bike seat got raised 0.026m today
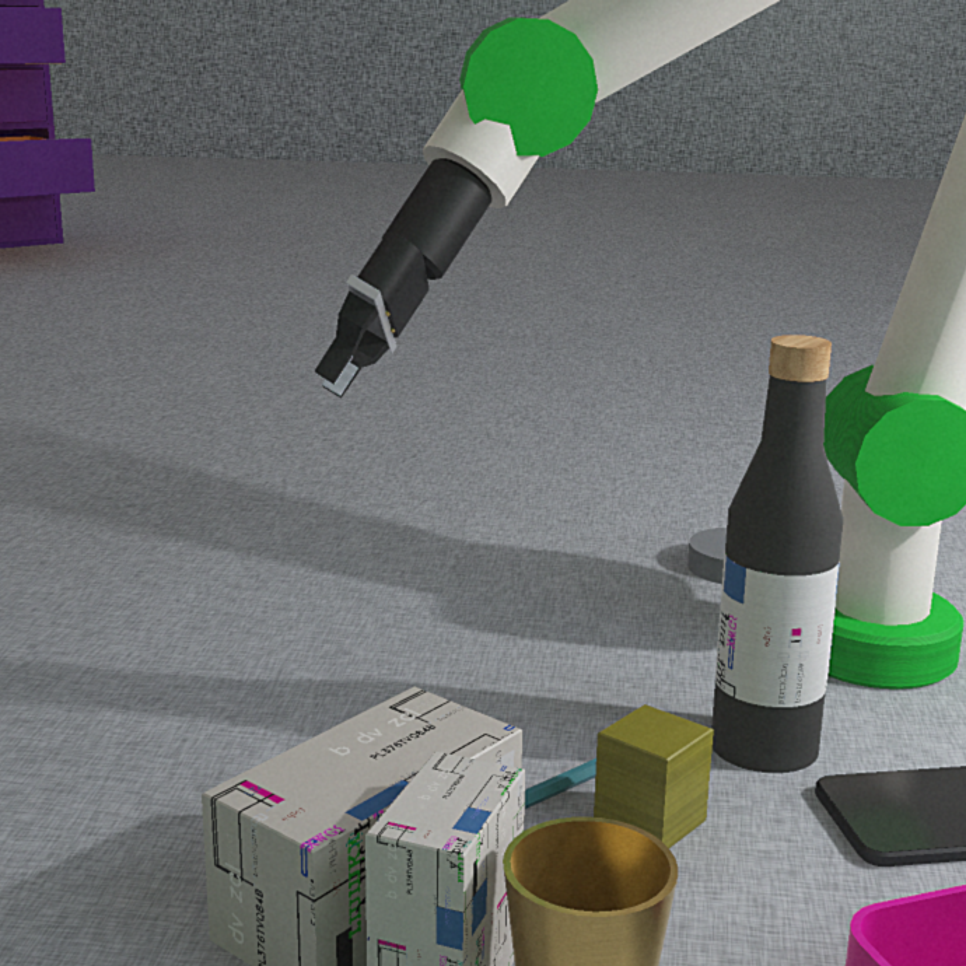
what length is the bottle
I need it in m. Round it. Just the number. 0.24
